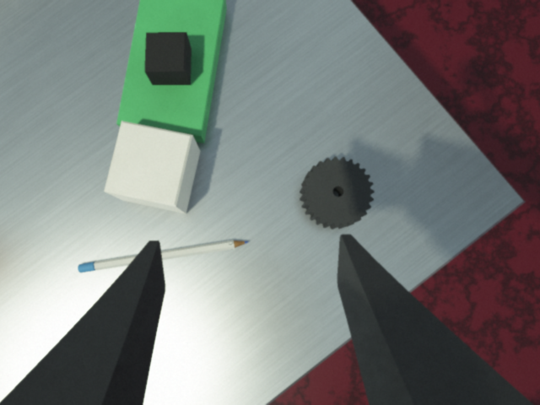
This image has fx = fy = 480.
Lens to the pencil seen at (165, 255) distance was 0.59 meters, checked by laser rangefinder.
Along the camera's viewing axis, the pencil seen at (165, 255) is 0.59 meters out.
